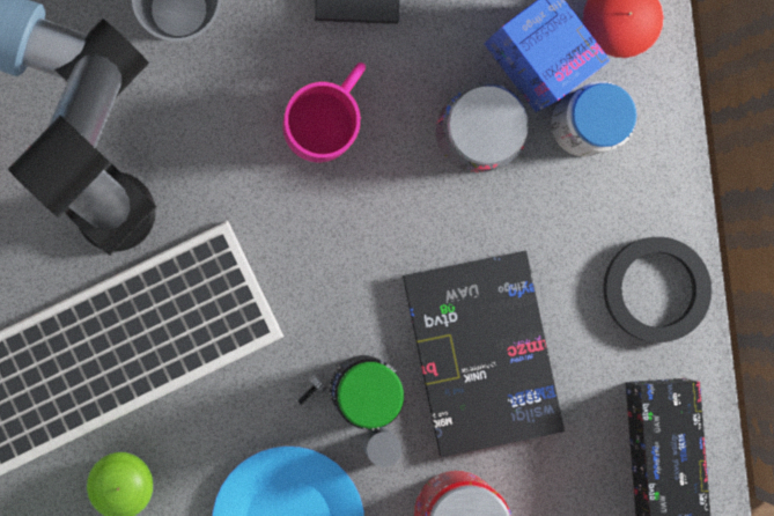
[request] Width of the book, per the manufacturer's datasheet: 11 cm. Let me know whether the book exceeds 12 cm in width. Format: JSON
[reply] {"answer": false}
